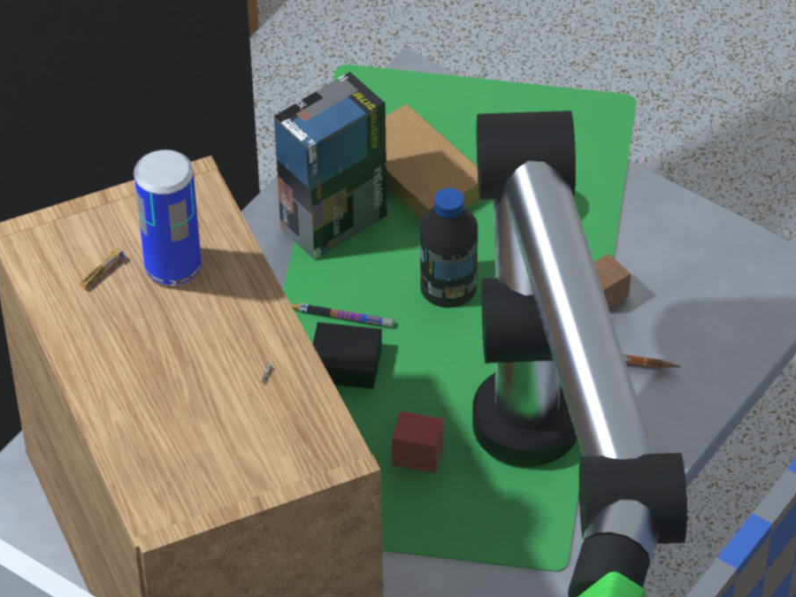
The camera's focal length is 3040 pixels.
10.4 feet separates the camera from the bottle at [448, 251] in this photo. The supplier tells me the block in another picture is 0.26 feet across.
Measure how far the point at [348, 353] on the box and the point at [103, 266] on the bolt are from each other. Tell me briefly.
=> It comes to 1.4 feet.
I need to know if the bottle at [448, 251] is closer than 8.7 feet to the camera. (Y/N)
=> N.
